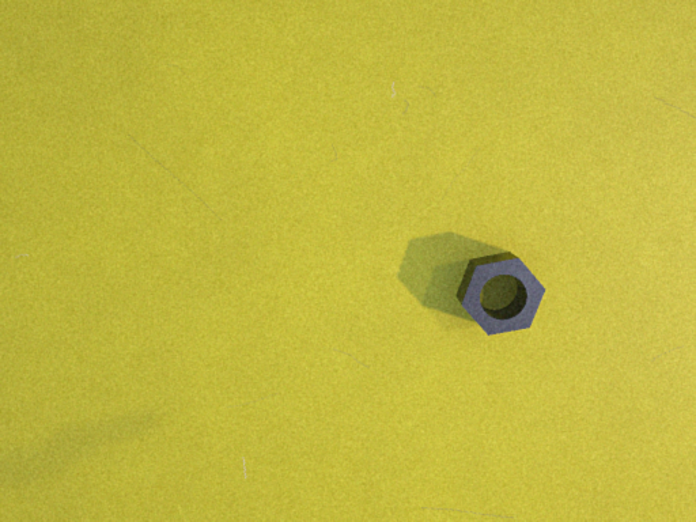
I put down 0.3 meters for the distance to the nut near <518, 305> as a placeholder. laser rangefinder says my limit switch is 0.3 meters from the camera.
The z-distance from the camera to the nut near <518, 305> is 0.26 meters.
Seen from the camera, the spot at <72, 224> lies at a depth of 0.27 meters.
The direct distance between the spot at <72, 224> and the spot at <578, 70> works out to 0.24 meters.
